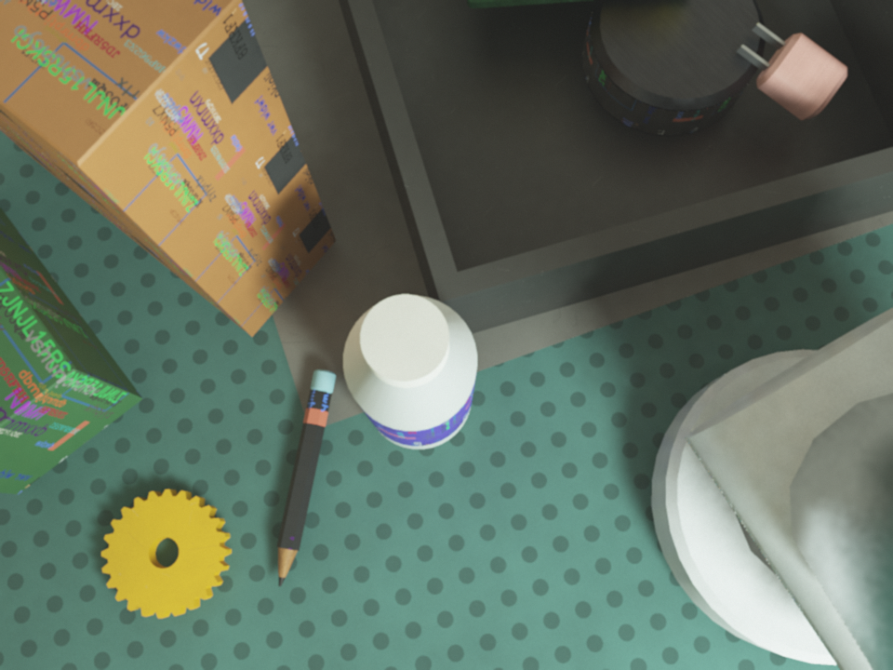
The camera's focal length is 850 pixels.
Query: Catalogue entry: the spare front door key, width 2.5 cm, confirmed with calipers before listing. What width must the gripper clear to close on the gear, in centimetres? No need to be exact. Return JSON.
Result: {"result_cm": 6}
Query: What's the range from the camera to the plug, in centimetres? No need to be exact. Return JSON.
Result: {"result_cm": 39}
